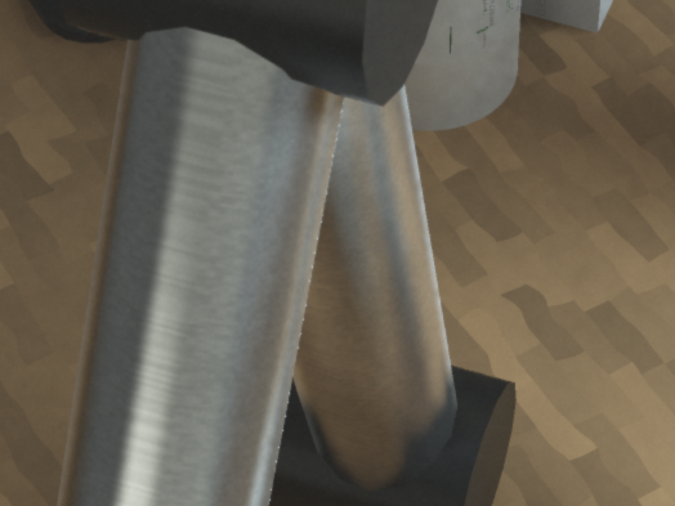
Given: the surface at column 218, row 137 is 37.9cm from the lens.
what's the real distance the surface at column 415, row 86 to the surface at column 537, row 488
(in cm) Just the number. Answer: 16.4
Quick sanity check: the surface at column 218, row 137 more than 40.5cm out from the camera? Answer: No.
